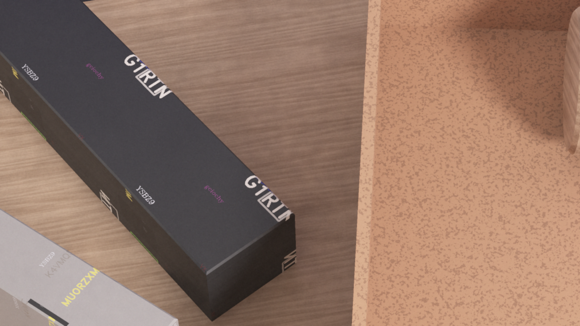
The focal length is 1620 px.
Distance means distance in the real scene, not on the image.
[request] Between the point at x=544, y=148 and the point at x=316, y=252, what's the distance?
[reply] 111 millimeters
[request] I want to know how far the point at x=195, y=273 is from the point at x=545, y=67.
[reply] 196 millimeters
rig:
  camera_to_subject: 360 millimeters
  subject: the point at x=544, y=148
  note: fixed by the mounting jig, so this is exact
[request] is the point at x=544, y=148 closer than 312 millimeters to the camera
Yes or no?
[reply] no
